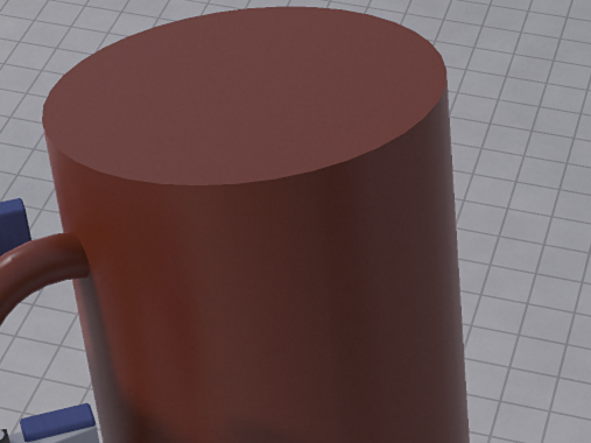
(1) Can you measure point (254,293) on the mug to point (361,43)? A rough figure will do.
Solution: around 3 in
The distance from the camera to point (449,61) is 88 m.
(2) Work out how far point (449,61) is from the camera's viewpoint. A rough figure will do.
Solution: I think there's been a mix-up: it looks like 88 in, not 88 m.
